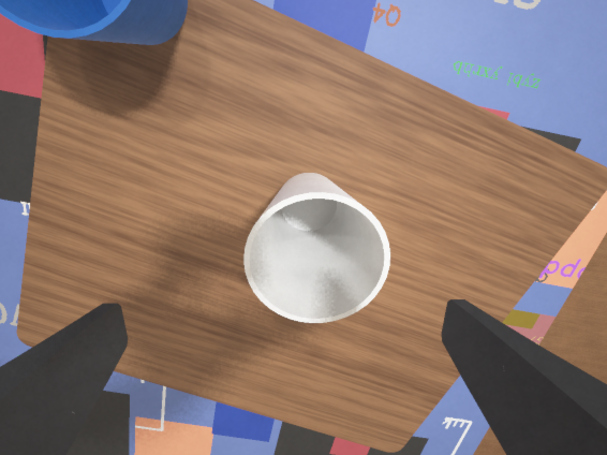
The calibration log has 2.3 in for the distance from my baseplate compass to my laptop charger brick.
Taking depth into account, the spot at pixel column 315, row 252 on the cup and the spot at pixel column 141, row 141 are 6.5 in apart.
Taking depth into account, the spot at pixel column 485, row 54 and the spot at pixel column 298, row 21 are 5.4 in apart.
